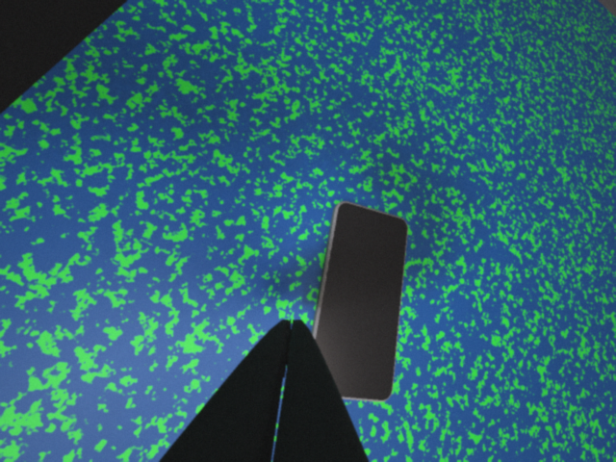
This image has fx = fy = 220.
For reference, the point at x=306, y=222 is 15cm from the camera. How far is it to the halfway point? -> That would be 7.5cm.
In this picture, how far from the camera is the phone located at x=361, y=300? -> 14.3cm.
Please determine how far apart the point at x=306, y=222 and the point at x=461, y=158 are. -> 16.1cm
